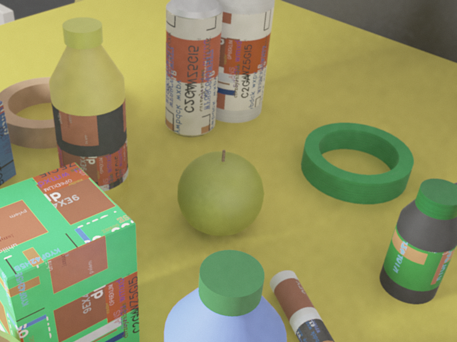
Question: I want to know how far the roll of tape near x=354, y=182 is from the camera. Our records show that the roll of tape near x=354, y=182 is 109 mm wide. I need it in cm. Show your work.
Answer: Actual size = 10.9 cm (from the question)
Edges: (303, 152), (410, 174)
Size in pixels = √((410 − 303)² + (174 − 152)²) = 109 px
Focal length ≈ 590 px
Depth = focal length × actual size ÷ size in pixels = 590 × 10.9 ÷ 109 = 59.0 cm
